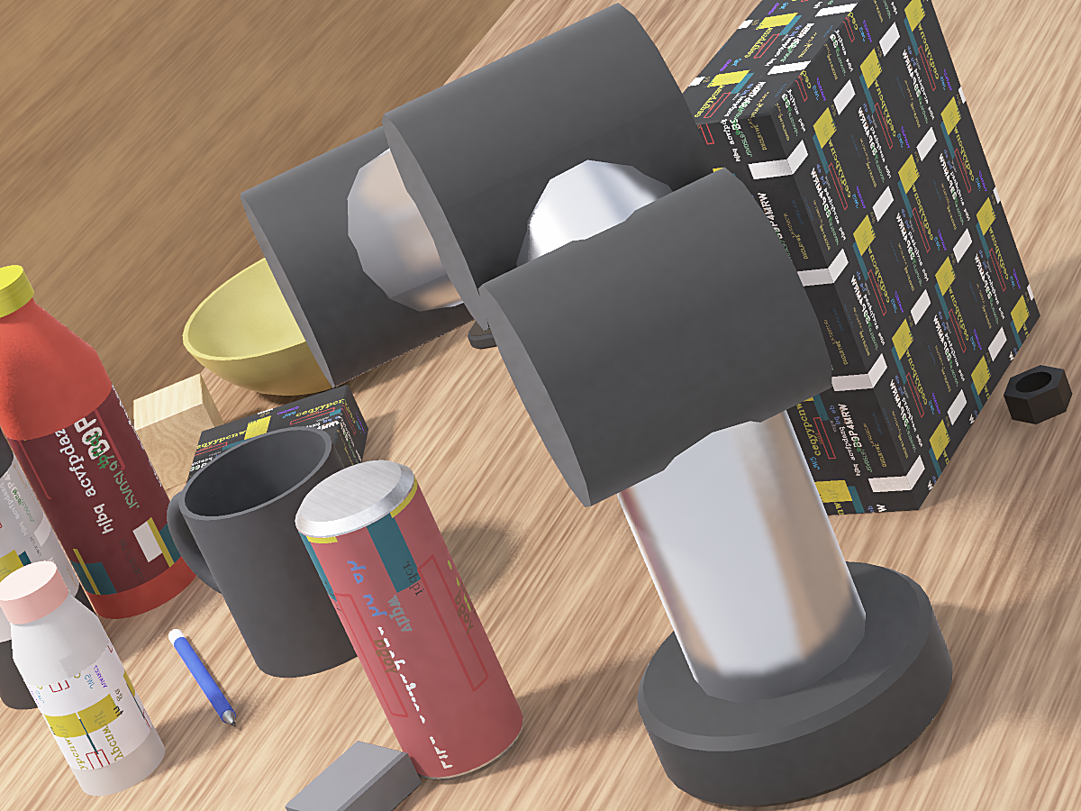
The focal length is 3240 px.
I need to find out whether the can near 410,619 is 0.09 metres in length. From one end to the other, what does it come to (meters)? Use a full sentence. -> The overall length of the can near 410,619 works out to 0.14 metres.
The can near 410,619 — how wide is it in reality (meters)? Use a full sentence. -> The can near 410,619 measures 0.05 metres across.
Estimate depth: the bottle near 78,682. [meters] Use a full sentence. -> Relative to the camera, the bottle near 78,682 sits at a depth of 1.45 metres.
